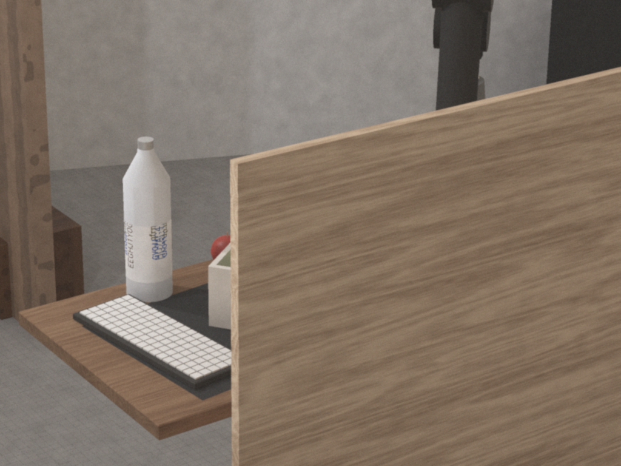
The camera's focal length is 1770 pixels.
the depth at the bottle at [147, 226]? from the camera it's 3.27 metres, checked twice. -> It's 3.27 metres.
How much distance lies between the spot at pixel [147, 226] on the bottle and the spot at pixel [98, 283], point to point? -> Straight line: 2.15 metres.
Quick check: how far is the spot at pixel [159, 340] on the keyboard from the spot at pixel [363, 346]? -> Straight line: 0.53 metres.
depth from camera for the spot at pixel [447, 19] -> 3.27 metres.
